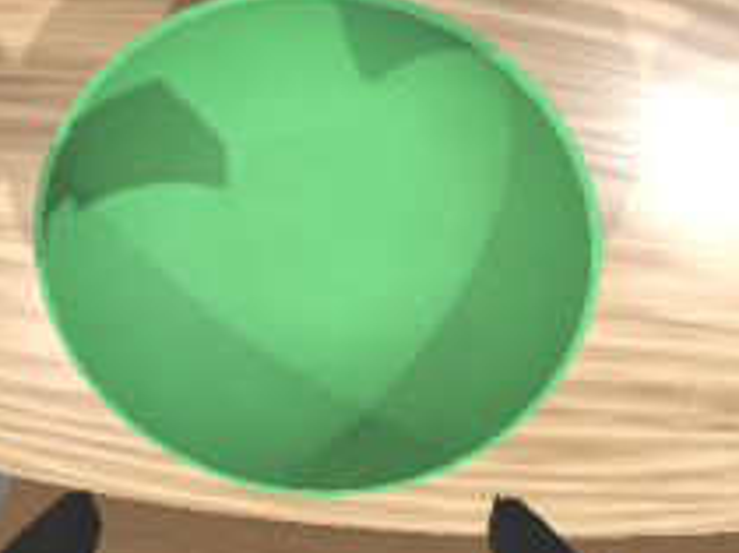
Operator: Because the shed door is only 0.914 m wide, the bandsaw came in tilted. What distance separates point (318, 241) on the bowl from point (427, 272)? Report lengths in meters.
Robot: Roughly 0.041 m
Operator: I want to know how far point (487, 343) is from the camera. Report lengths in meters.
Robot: Roughly 0.23 m
